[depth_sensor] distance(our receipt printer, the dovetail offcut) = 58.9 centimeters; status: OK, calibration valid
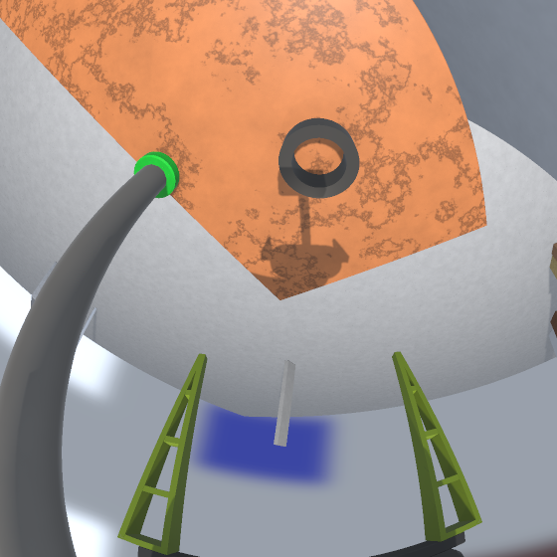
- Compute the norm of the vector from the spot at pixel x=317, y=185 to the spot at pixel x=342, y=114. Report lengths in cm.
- 11.4 cm.
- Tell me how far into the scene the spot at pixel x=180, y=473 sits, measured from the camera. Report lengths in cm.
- 7.4 cm.
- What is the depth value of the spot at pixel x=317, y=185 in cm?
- 34.9 cm.
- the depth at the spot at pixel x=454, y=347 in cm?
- 200.2 cm.
